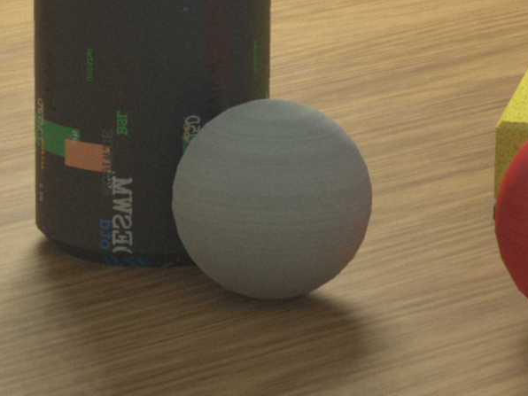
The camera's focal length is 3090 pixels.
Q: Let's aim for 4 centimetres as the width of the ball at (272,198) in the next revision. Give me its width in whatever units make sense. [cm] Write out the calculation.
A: Depth ~ 86.7 cm
Opposite edges: (173, 199), (371, 199)
Size in the image = 371 - 173 = 198 px
Actual size = depth * size in the image / focal length = 86.7 * 198 / 3090 = 5.6 cm
